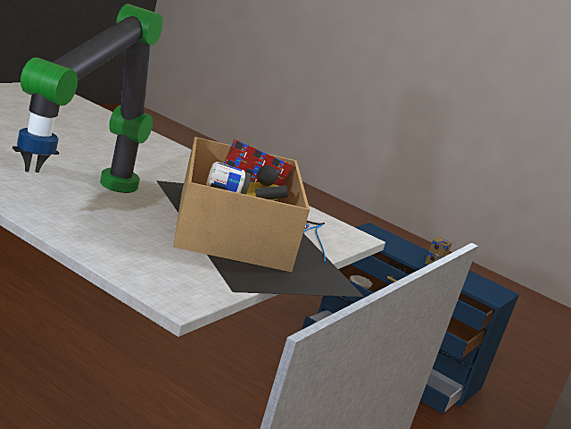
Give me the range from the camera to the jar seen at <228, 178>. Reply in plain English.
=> The distance from the camera to the jar seen at <228, 178> is 202 centimetres.
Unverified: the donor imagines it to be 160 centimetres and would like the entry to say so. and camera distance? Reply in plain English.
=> Seen from the camera, the jar seen at <228, 178> lies at a depth of 202 centimetres.
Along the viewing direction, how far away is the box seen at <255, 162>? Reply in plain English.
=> The box seen at <255, 162> is at a depth of 221 centimetres.
